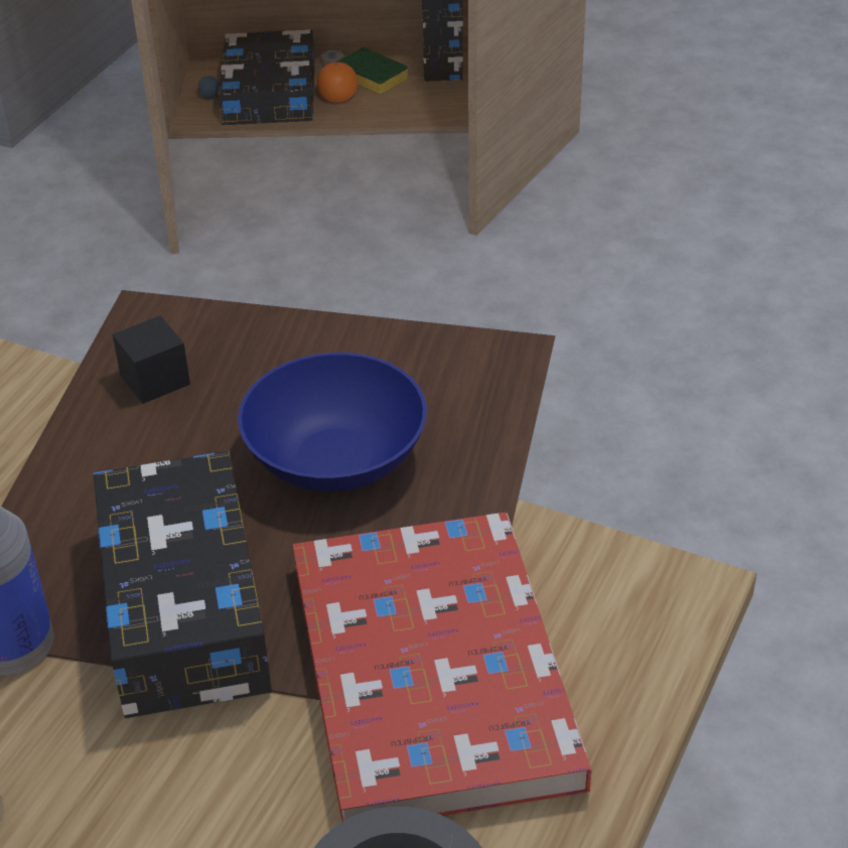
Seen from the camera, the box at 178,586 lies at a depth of 107.2 centimeters.
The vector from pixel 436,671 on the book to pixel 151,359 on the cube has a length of 38.1 centimeters.
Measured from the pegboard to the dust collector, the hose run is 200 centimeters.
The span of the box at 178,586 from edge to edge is 9.9 centimeters.
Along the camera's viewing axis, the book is 105.1 centimeters out.
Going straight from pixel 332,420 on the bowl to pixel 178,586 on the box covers 25 centimeters.
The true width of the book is 15.6 centimeters.
